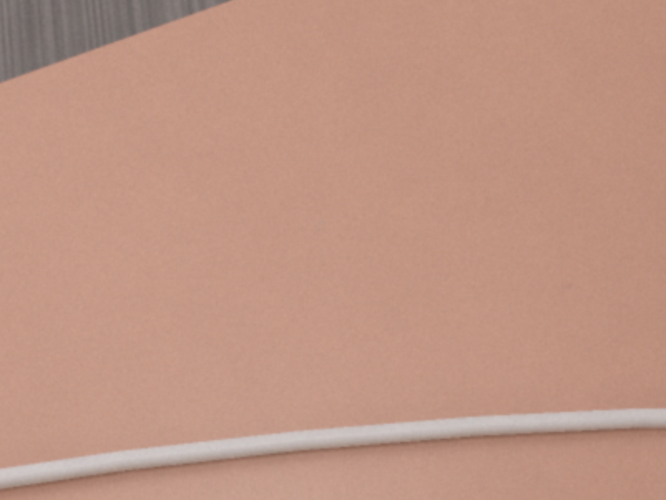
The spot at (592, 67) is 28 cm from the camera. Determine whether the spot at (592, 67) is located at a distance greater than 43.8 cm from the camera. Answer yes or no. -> No.
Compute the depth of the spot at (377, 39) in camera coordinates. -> 27.8 cm.
